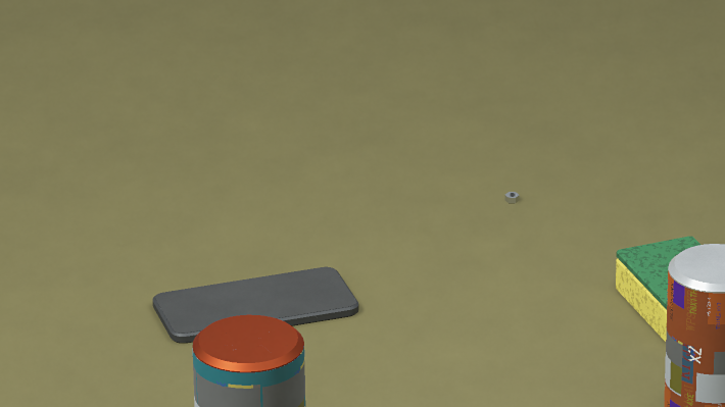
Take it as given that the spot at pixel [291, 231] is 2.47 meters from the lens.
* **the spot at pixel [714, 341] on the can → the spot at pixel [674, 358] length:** 0.03 meters.
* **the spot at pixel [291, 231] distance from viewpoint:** 2.47 meters.
